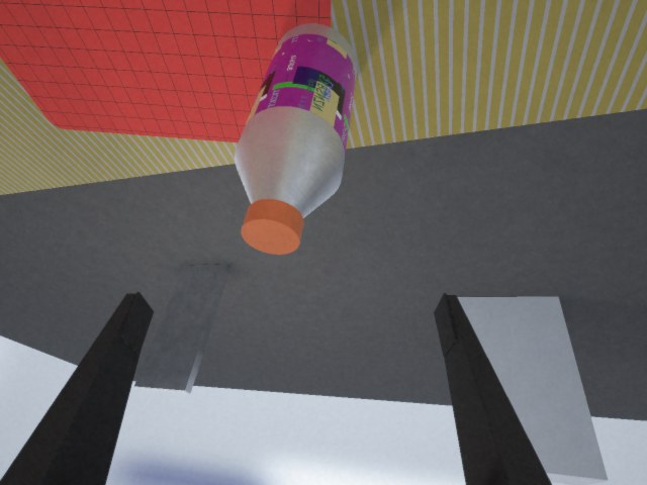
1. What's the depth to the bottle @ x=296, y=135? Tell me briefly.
Depth: 7.2 inches.
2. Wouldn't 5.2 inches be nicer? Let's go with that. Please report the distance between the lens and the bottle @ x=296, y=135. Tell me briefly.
It's about 7.2 inches away.
